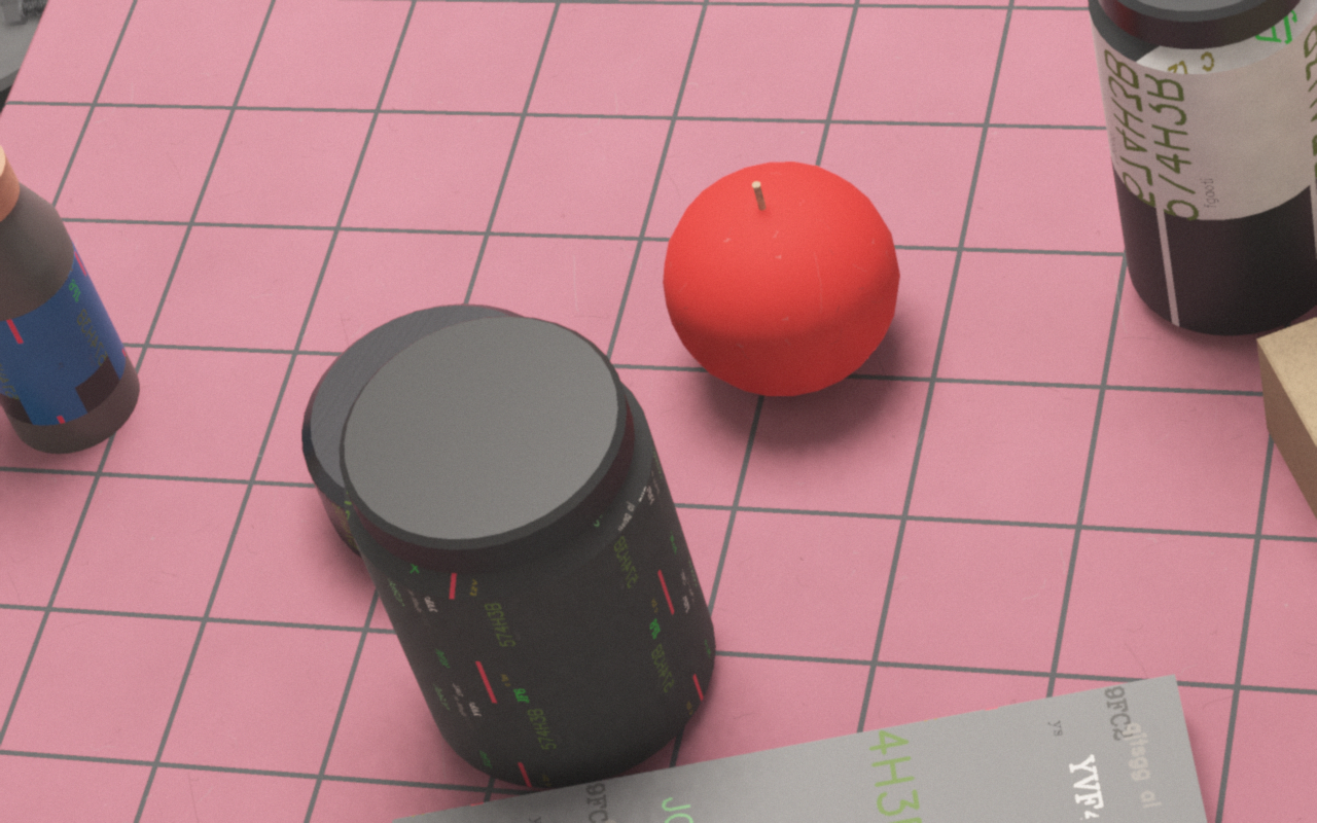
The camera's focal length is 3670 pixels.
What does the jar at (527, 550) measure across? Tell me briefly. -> 3.3 in or so.
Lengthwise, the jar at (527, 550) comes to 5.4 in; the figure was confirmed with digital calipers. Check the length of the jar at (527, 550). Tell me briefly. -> 5.4 in.
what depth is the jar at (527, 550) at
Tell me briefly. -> 37.6 in from the camera.
